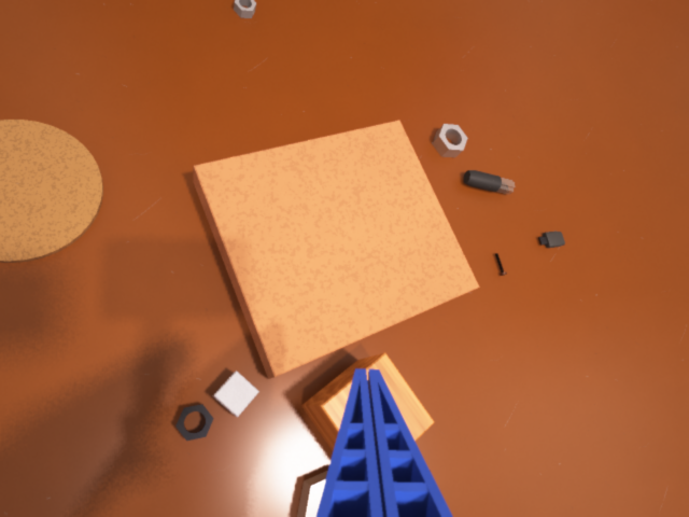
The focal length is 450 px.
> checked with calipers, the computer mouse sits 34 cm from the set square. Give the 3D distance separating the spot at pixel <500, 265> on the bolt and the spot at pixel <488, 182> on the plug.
My estimate is 7 cm.
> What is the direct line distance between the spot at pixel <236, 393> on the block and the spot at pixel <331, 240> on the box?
My estimate is 12 cm.
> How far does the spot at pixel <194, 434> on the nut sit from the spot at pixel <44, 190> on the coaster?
My estimate is 18 cm.
